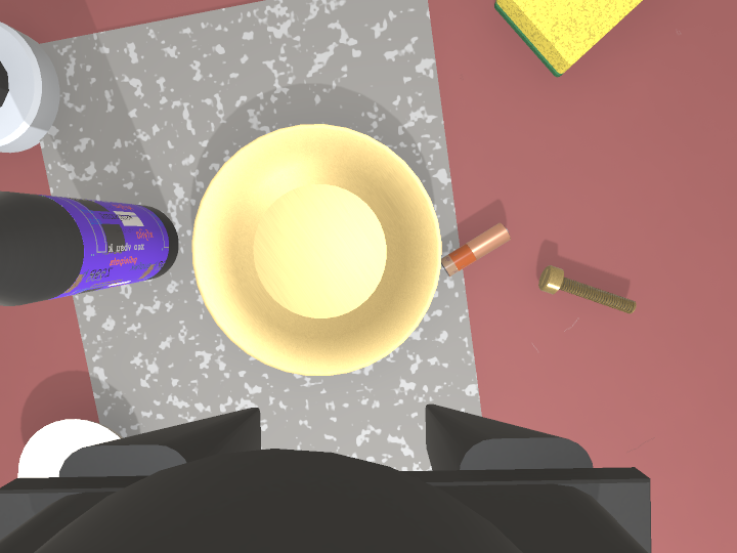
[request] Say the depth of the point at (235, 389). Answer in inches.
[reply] 13.7
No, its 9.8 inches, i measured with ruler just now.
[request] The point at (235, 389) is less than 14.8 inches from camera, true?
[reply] yes
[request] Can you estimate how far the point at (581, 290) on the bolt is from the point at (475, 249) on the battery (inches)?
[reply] 2.3
